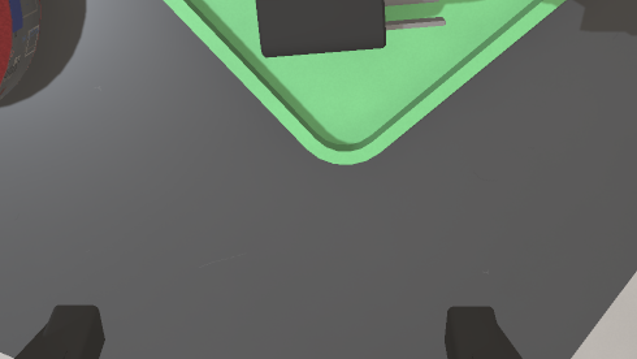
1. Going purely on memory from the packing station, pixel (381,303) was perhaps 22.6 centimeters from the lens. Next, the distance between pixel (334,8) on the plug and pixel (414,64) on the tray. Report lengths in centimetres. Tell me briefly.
About 5.3 centimeters apart.
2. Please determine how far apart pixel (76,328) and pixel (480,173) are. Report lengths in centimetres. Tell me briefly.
Straight line: 20.7 centimeters.
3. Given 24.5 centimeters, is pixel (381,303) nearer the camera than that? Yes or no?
no
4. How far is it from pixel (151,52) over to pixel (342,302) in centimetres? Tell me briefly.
roughly 12 centimeters
